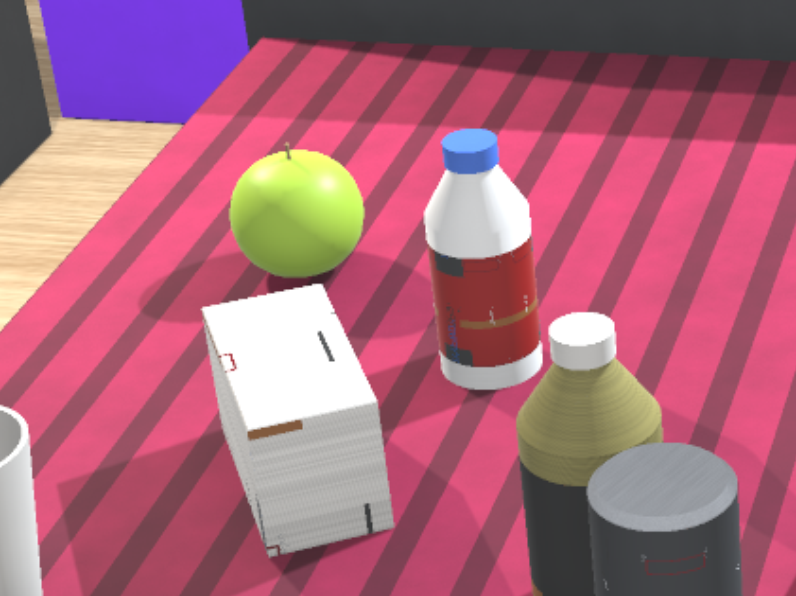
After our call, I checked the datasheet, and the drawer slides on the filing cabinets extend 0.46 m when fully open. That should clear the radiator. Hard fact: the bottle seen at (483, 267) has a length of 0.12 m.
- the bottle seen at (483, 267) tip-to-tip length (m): 0.12
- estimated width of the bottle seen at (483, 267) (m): 0.05
